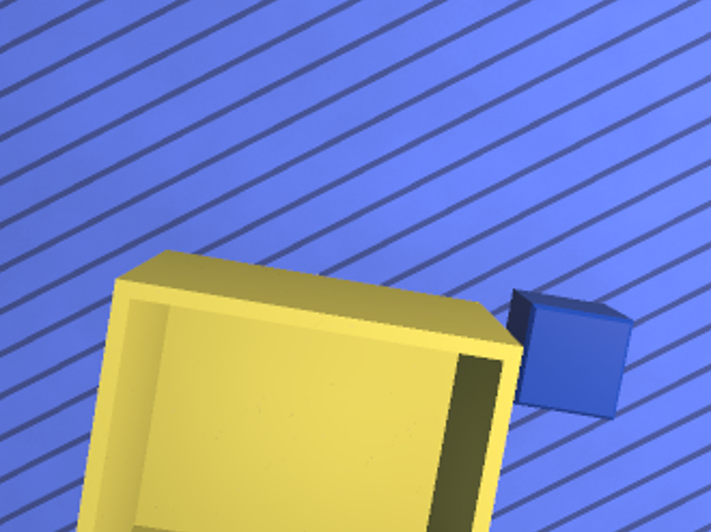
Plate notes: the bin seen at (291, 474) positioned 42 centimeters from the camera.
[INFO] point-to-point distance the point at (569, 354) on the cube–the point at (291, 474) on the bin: 14 centimeters
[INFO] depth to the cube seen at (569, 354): 37.6 centimeters
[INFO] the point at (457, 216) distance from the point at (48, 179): 18.6 centimeters
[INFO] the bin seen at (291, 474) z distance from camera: 42 centimeters
